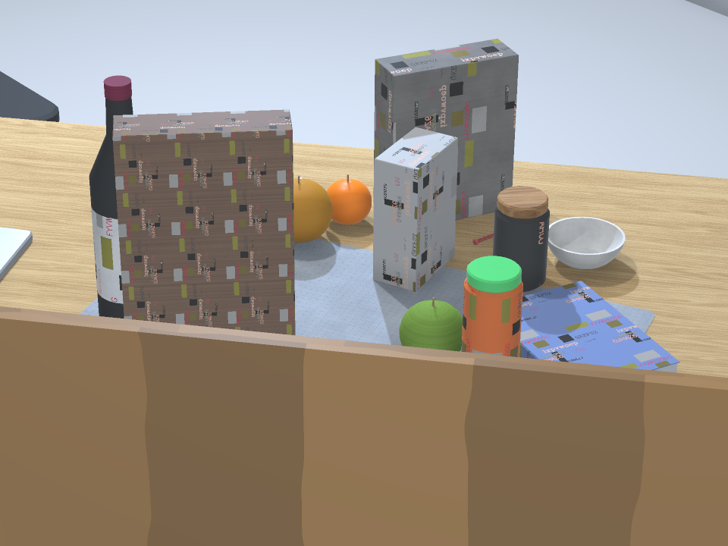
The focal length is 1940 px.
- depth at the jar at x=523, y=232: 2.29 m
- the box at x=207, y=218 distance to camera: 2.07 m
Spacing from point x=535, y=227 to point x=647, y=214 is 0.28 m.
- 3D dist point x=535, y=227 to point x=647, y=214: 0.28 m
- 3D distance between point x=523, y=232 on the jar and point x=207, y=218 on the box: 0.42 m
